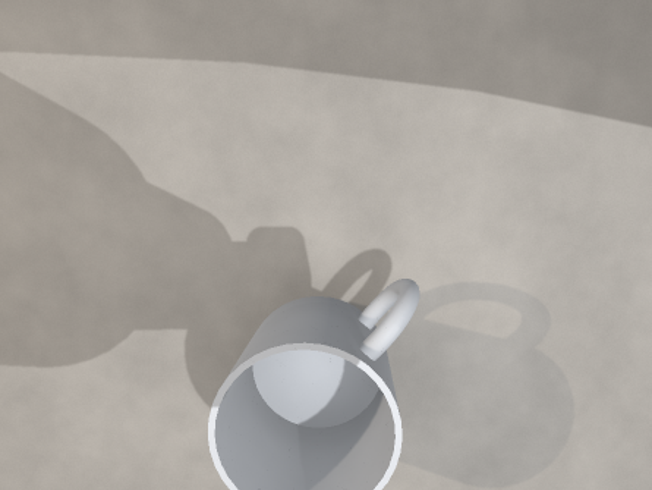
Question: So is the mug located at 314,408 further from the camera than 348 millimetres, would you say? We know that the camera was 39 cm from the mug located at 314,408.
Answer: Yes

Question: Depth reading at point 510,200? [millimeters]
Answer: The depth is 370 millimetres.

